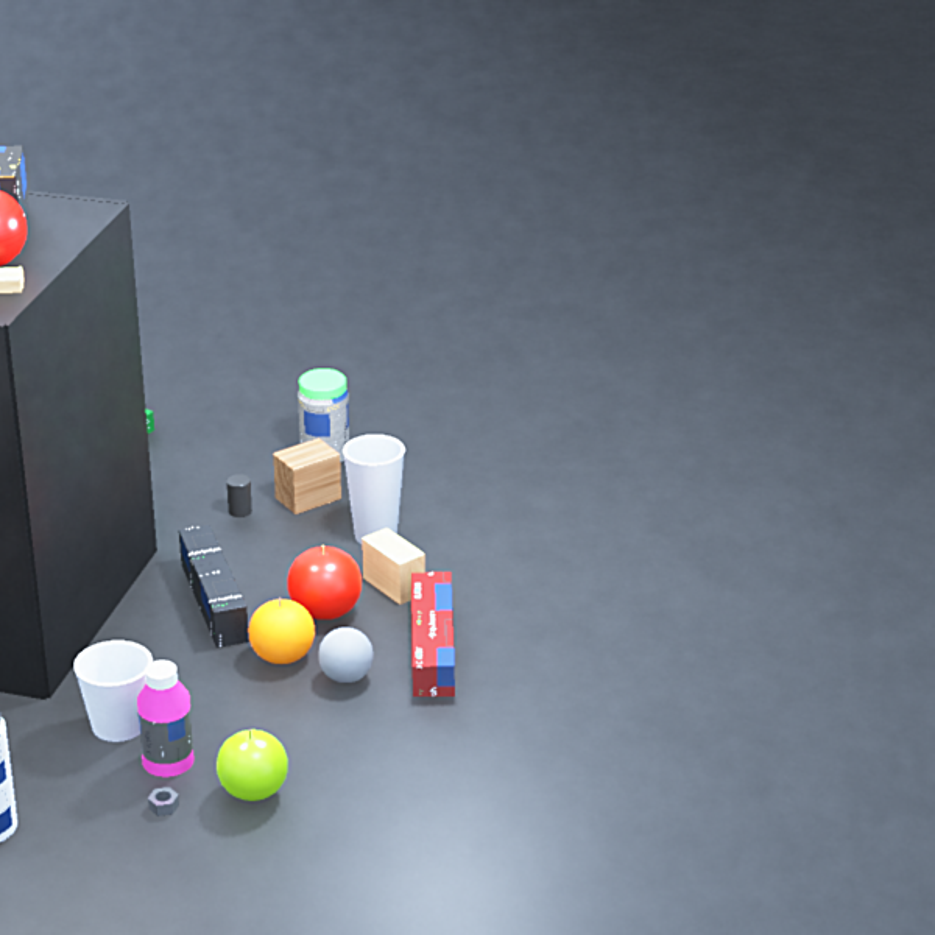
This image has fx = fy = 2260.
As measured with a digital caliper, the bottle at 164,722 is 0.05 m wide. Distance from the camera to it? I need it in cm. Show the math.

Real size: about 5.0 cm (from the question)
Opposite edges: (138, 720), (189, 716)
Size in pixels = sqrt((189 - 138)^2 + (720 - 716)^2) = 51 px
Depth = focal length * real size / size in pixels = 2260 * 5.0 / 51 = 221.6 cm
